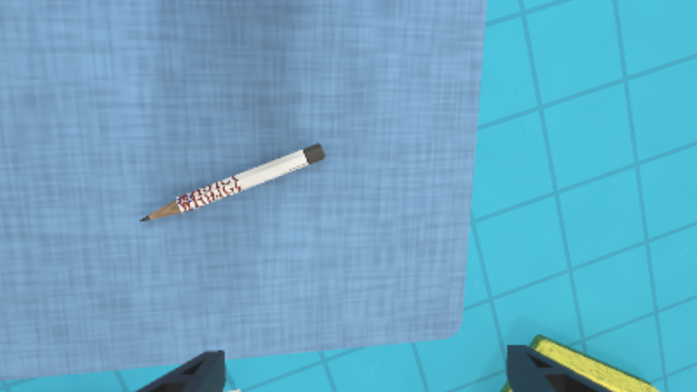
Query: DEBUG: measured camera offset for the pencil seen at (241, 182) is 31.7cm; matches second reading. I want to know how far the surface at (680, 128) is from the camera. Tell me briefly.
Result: 36.2cm from the camera.
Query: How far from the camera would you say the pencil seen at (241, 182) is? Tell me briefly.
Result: According to the information above, 31.7cm.
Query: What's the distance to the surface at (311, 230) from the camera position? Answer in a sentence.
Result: The camera is 34.2cm from the surface at (311, 230).
